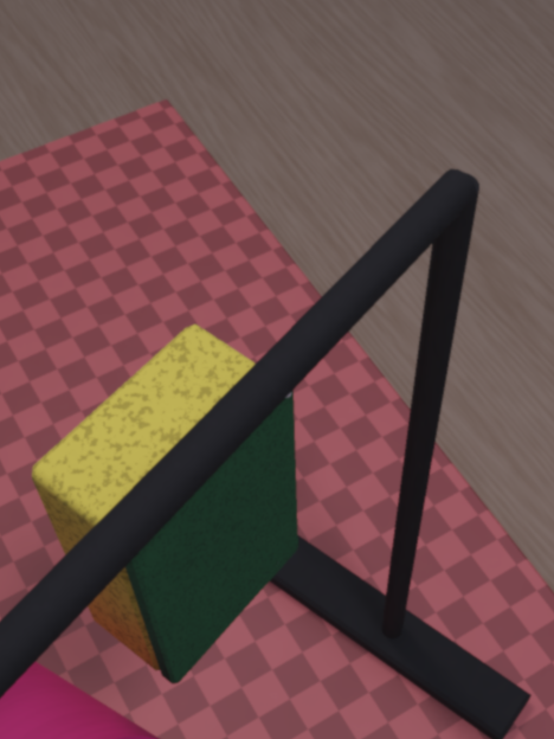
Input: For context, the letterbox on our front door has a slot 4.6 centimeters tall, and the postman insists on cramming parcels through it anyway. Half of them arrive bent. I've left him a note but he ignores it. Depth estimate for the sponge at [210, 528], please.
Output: Roughly 28.4 centimeters.
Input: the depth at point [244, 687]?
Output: 56.8 centimeters.
